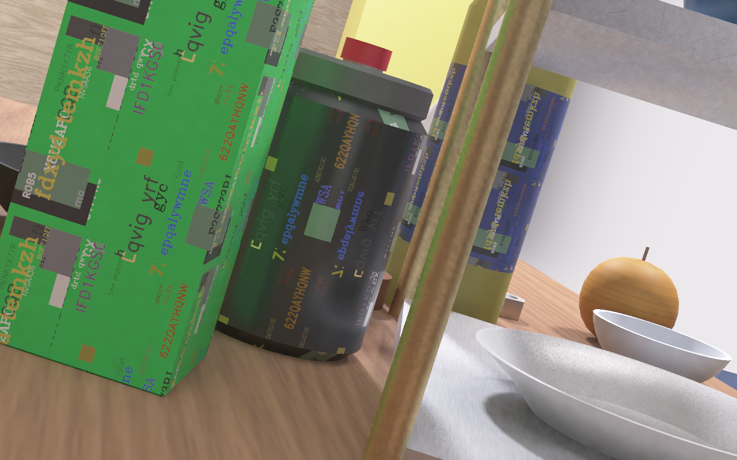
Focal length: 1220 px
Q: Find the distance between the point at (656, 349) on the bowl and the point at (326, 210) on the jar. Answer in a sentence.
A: As the crow flies, the point at (656, 349) on the bowl to the point at (326, 210) on the jar is 30 cm.
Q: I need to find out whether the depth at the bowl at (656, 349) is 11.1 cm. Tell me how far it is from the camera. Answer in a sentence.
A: Relative to the camera, the bowl at (656, 349) sits at a depth of 72.7 cm.
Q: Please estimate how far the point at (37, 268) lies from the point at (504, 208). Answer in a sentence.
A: Between the point at (37, 268) and the point at (504, 208), the distance is 36 cm.
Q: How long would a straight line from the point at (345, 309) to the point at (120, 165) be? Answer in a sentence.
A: The point at (345, 309) and the point at (120, 165) are 15.3 cm apart.
